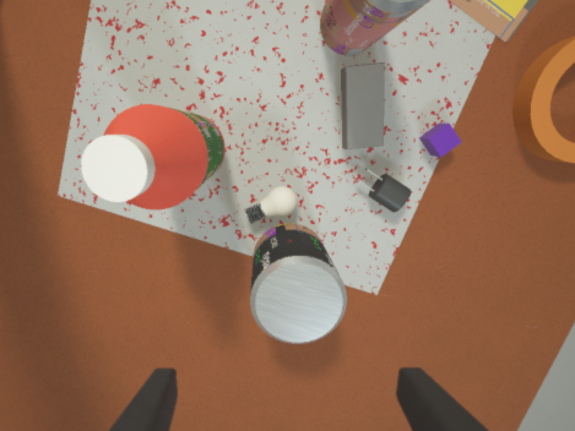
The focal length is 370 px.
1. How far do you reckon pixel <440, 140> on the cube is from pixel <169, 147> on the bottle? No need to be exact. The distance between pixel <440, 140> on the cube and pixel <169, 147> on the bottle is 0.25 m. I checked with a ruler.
0.25 m
